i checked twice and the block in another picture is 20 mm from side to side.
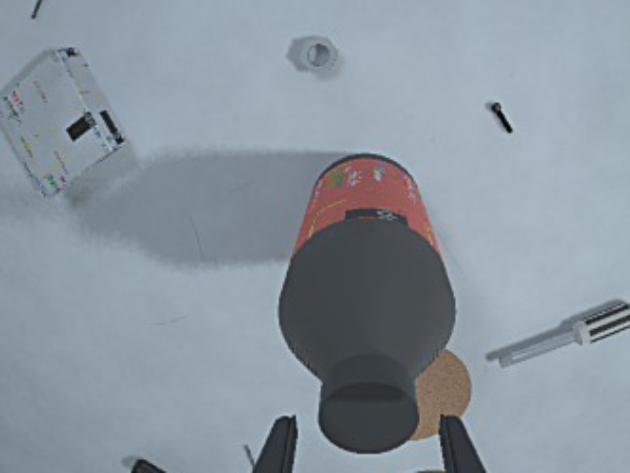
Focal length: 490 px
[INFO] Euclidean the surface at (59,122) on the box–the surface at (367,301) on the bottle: 229 mm
